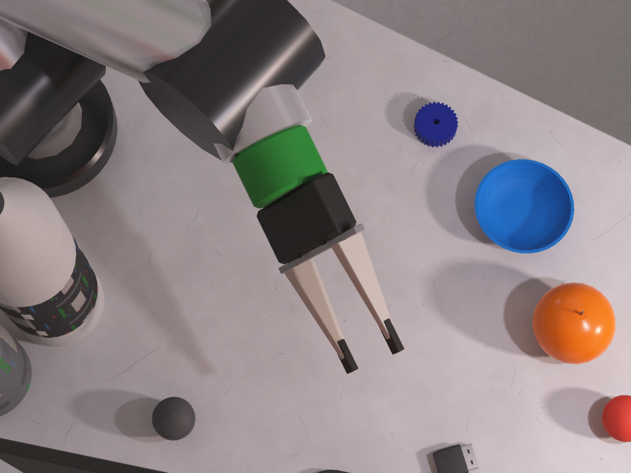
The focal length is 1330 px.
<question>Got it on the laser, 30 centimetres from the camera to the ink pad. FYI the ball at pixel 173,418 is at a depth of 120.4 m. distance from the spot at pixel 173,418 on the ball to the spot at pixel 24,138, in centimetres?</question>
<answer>28.3 centimetres</answer>
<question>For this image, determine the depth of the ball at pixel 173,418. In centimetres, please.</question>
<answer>I think there's been a mix-up: it looks like 120.4 centimetres, not 120.4 m.</answer>
